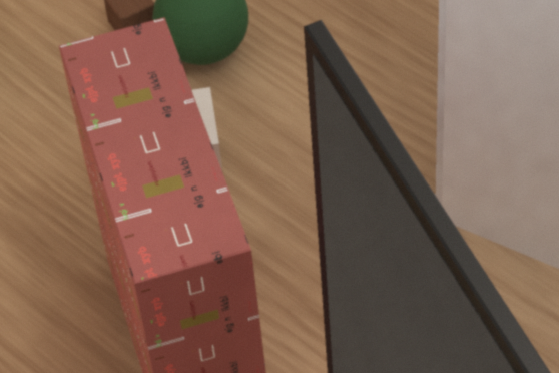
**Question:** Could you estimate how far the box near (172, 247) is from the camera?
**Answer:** Approximately 915 mm.

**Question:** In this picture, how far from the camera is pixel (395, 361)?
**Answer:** Approximately 793 mm.

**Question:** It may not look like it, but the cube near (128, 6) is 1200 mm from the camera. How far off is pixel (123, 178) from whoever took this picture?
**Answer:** Approximately 892 mm.

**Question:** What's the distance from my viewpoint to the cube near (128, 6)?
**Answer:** 1200 mm.

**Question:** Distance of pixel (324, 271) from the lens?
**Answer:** Approximately 815 mm.

